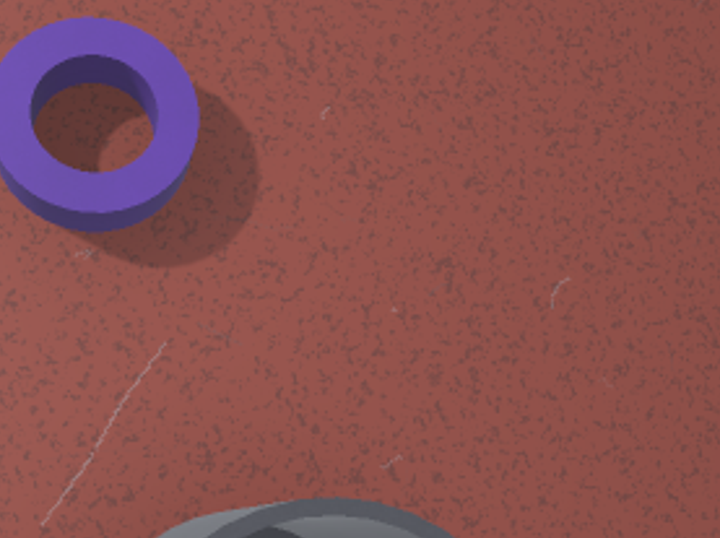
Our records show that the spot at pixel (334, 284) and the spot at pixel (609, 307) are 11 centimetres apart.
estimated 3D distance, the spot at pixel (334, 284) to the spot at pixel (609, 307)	11 centimetres
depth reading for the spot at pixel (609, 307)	43 centimetres
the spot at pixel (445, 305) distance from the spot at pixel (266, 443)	9 centimetres
